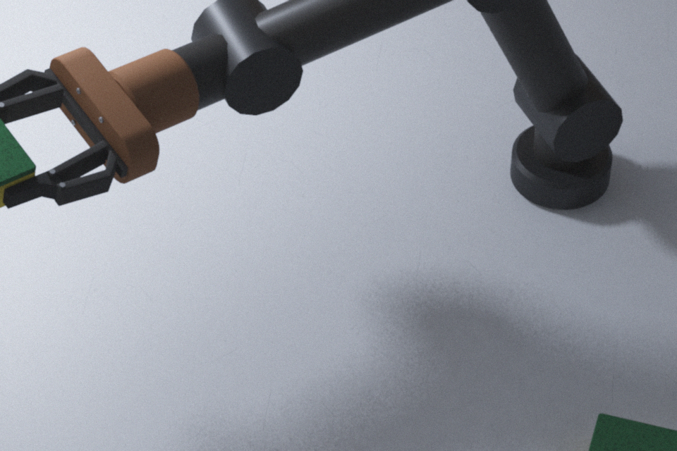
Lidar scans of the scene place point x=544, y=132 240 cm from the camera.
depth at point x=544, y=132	240 cm
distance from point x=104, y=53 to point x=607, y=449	96 cm
